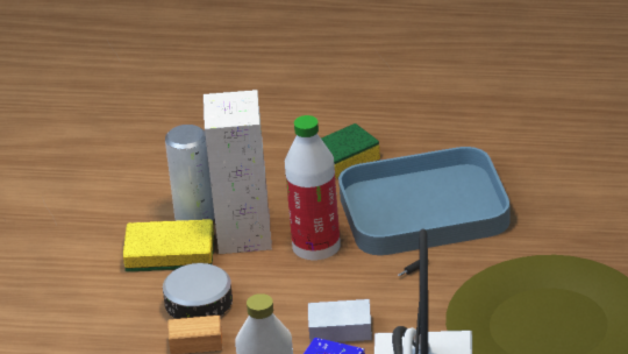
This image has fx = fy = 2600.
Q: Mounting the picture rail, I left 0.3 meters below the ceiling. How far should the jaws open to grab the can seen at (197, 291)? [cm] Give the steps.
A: Distance from the camera ~ 321.6 cm
Edges: (163, 292), (230, 288)
Size in the image = sqrt((230 - 163)**2 + (292 - 288)**2) = 67 px
Actual size = distance from the camera * size in the image / focal length = 321.6 * 67 / 2600 = 8.3 cm
